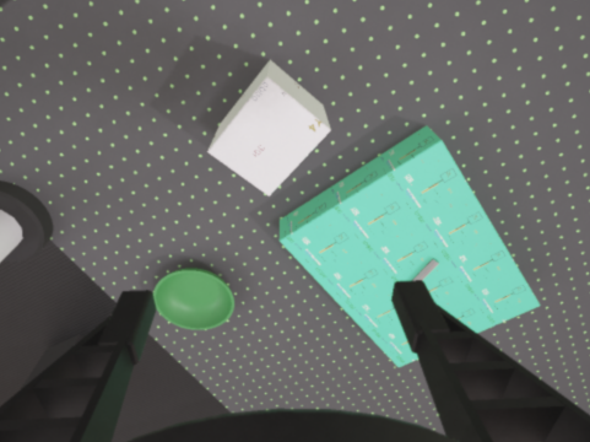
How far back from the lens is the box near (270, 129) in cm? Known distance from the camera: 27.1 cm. 27.1 cm
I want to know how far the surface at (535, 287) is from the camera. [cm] about 45.5 cm
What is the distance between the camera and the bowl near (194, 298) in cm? about 44.8 cm
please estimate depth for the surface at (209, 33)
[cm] about 29.4 cm
